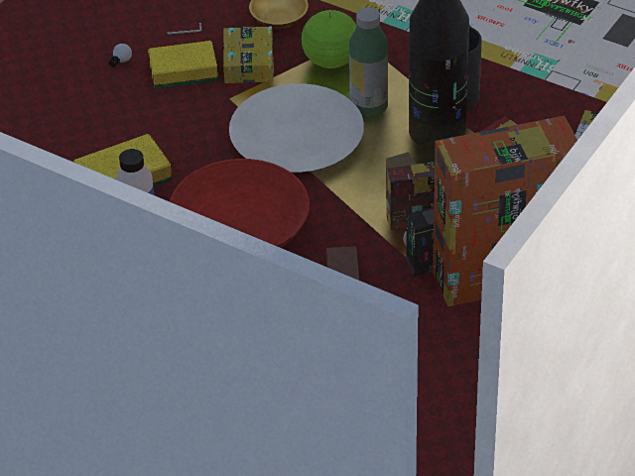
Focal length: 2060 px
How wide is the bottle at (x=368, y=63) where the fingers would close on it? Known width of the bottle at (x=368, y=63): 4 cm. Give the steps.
True size ≈ 4.0 cm, as given
So the width is 4.0 cm.
